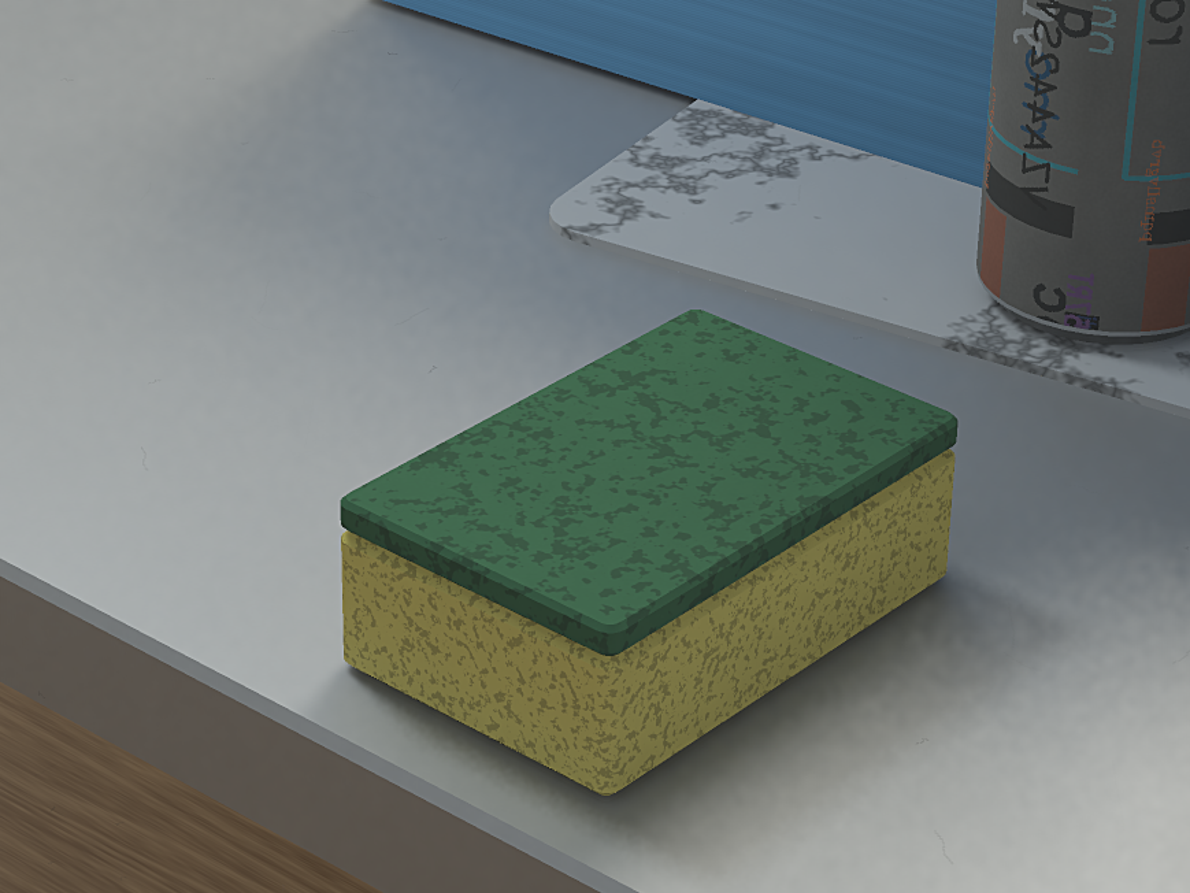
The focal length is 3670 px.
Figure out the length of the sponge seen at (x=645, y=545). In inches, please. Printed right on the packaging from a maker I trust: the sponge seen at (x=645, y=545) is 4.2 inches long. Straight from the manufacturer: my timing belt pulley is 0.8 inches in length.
4.2 inches
